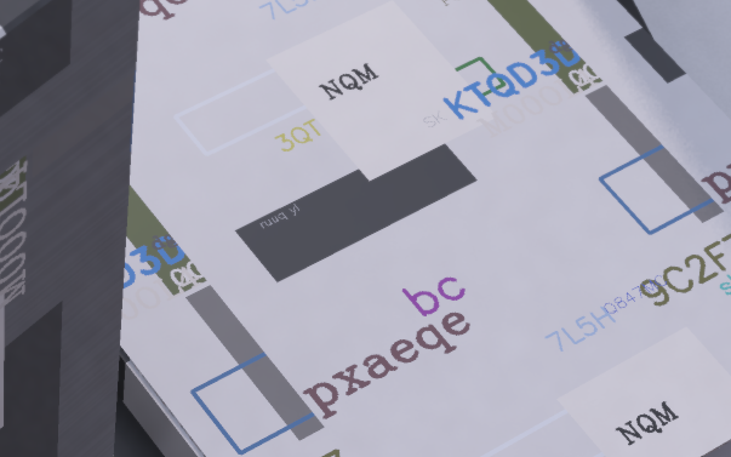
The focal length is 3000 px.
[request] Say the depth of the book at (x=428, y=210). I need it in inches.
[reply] 25.1 inches or so.
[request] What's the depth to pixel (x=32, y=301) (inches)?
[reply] It's roughly 20.1 inches from the lens.
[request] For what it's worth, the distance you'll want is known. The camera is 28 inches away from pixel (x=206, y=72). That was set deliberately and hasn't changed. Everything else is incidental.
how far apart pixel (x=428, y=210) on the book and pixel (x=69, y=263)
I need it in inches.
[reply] I get 6 inches.
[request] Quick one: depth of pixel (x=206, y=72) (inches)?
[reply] 28 inches, as you mentioned.
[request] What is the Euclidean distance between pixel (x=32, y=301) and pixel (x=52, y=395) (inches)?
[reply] 1.5 inches
